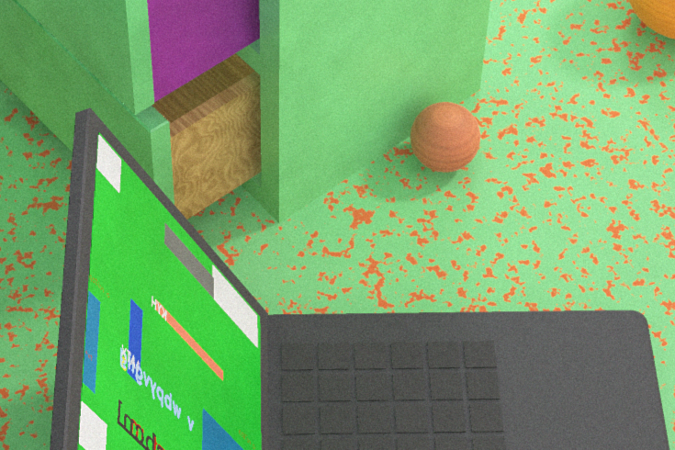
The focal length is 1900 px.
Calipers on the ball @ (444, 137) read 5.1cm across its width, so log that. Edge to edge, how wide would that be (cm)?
5.1cm
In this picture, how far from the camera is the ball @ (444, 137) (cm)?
~140.5cm
